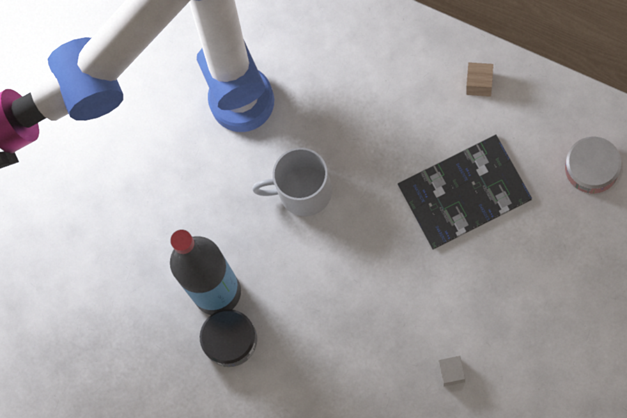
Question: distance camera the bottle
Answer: about 2.05 meters

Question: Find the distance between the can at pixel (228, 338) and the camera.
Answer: about 2.21 meters

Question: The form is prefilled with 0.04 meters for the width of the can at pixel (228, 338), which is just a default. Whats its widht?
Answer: about 0.09 meters

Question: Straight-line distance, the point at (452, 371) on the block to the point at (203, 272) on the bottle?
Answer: about 0.41 meters

